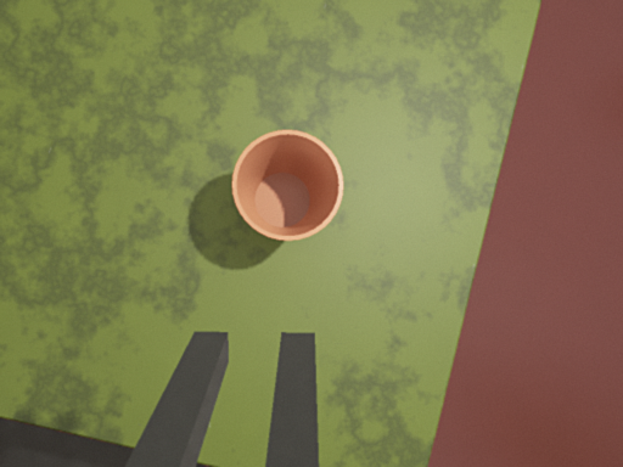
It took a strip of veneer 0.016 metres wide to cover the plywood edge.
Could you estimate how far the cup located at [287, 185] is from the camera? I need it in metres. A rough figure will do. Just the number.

0.5

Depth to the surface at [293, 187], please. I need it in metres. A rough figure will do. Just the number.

0.5

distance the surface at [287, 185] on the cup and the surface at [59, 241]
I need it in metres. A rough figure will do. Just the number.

0.22

